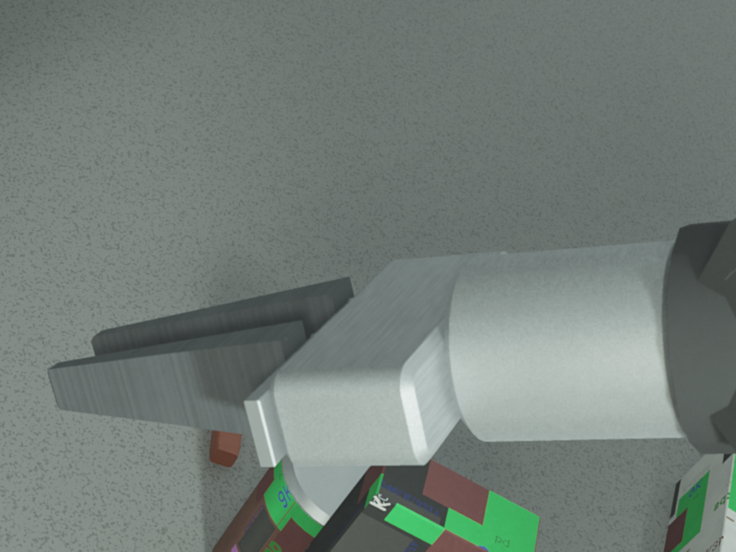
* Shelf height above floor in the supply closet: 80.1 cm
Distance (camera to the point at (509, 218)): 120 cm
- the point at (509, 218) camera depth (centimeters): 120
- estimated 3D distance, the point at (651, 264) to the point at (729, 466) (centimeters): 56.9
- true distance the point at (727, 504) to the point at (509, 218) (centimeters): 34.1
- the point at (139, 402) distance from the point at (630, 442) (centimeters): 61.1
